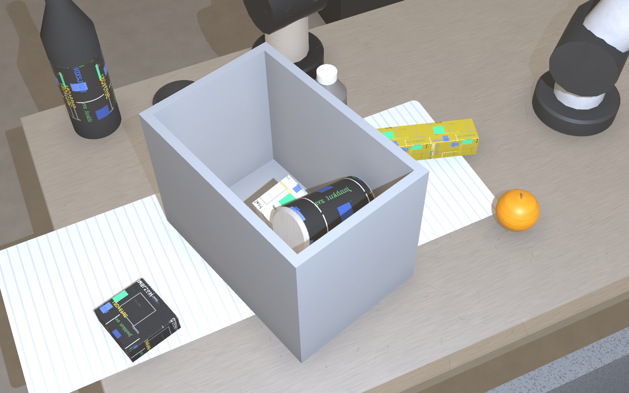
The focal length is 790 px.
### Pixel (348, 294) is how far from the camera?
963 mm

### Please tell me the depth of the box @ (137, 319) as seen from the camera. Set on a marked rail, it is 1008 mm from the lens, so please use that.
1008 mm

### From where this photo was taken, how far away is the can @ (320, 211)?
933 mm

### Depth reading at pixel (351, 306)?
996 mm

